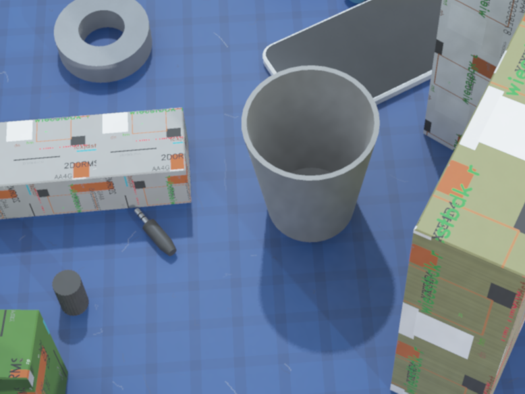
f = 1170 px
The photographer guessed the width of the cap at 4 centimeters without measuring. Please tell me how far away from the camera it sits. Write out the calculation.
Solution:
Actual size ≈ 1.6 cm
Edges: (57, 298), (83, 287)
Size in the image = sqrt((83 - 57)^2 + (298 - 287)^2) = 28 px
Distance from the camera = focal length * actual size / size in the image = 1170 * 1.6 / 28 = 66.9 cm
